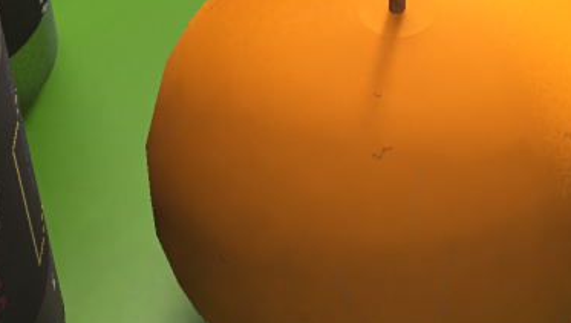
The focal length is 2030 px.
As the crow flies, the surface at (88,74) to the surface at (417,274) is 0.119 m.
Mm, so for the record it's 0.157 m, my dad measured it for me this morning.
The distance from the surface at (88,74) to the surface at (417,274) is 0.157 m.
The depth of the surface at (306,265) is 0.39 m.
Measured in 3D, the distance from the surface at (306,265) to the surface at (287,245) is 0.005 m.
